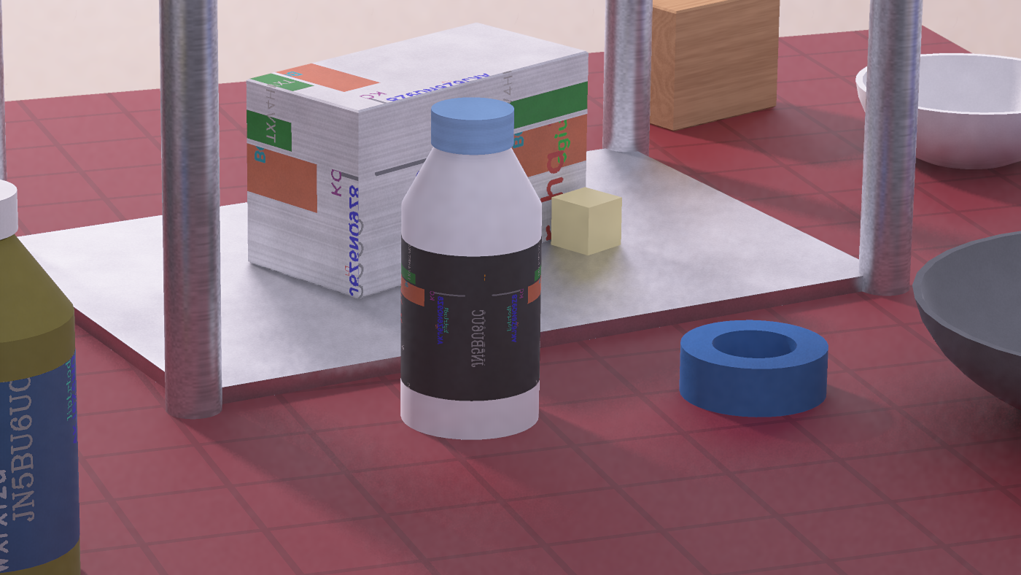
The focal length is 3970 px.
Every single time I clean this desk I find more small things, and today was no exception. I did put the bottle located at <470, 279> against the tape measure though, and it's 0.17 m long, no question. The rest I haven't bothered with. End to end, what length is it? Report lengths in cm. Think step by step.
Actual size ~ 17.0 cm (your figure)
There's nothing to calculate: the length is 17.0 cm.
